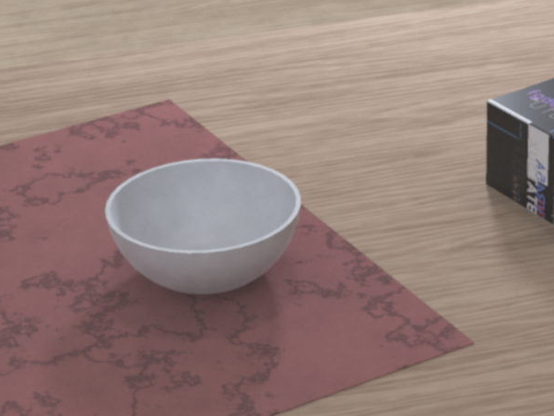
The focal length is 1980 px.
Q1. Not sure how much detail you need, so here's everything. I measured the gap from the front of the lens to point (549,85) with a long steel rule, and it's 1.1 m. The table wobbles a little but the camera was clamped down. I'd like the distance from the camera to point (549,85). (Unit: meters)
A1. 1.1

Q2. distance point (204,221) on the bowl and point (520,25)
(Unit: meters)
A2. 0.34

